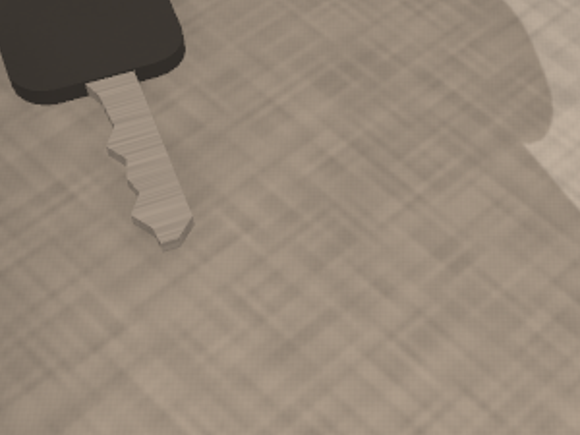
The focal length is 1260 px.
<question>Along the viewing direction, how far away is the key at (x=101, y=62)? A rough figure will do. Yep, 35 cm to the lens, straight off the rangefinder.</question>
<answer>35 cm.</answer>
